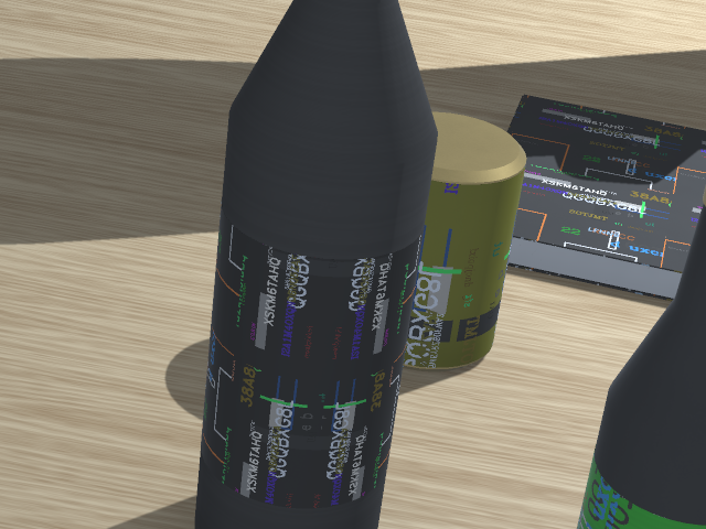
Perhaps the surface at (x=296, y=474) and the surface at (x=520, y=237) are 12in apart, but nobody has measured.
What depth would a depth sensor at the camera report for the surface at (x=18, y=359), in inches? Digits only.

30.1

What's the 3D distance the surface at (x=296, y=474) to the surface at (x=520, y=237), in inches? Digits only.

12.4

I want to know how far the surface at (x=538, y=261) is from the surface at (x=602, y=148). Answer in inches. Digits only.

5.7

